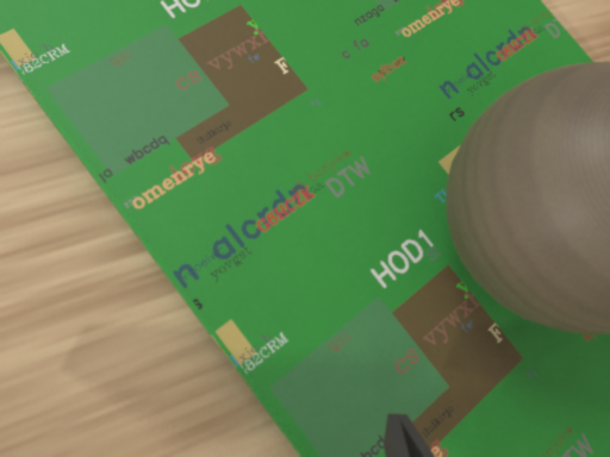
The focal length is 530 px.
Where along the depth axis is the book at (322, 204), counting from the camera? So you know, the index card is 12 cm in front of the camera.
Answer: 13.2 cm
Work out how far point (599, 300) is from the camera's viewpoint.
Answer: 9.4 cm
